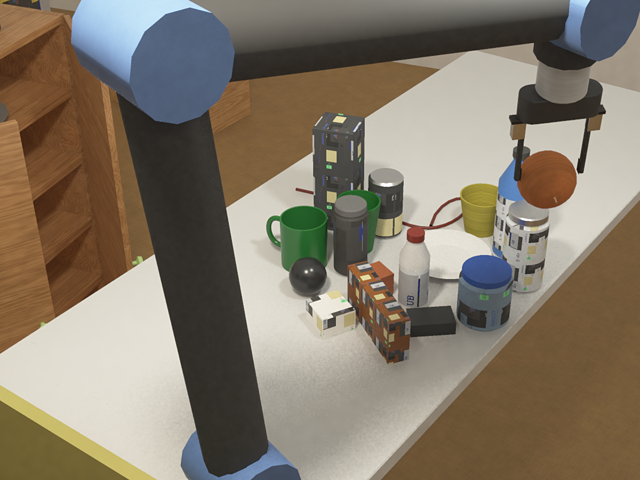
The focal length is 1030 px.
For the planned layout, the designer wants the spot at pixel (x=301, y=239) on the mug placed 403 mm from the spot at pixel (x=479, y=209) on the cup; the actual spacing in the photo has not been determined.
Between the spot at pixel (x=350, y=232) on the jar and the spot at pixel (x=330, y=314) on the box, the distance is 172 mm.
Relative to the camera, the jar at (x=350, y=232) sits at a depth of 1788 mm.
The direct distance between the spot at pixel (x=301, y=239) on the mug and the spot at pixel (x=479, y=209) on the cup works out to 345 mm.
